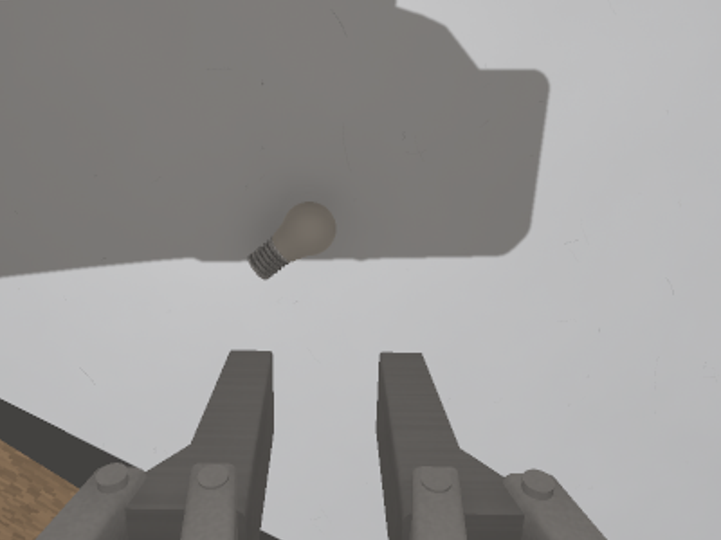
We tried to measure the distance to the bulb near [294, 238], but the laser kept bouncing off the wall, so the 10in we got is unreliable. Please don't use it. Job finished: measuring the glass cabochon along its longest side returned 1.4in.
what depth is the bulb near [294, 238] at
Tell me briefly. Approximately 7.9in.
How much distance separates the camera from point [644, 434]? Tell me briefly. That's 11in.
